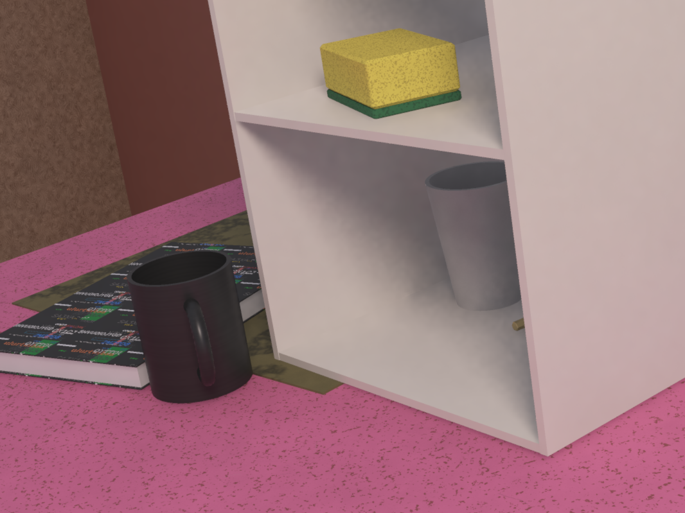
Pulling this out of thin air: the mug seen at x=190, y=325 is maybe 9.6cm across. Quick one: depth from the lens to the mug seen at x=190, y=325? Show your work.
Actual size ≈ 6.9 cm
Opposite edges: (139, 336), (242, 316)
Apparent size = sqrt((242 - 139)^2 + (336 - 316)^2) = 105 px
Focal length ≈ 1400 px
Depth = focal length * actual size / apparent size = 1400 * 6.9 / 105 = 92.0 cm
